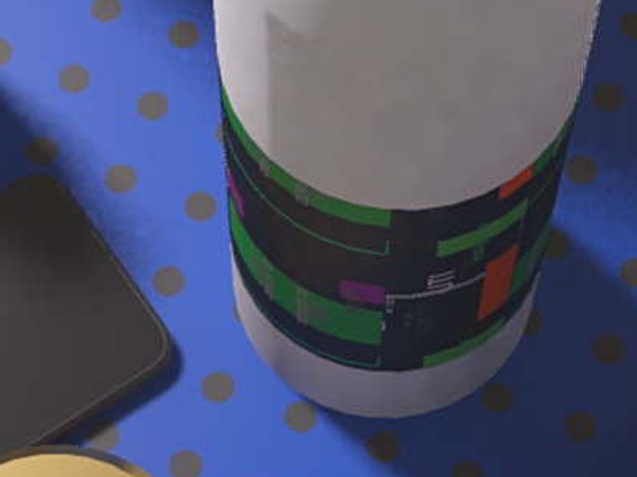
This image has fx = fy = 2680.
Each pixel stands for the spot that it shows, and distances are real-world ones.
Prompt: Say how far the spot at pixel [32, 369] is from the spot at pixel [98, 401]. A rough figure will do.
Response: 2cm

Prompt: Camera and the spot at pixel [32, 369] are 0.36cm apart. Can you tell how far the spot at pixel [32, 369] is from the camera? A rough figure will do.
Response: Roughly 76cm. The 0.36cm figure must have the wrong number or unit.

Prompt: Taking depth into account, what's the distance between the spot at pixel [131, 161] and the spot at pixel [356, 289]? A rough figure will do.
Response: 14cm

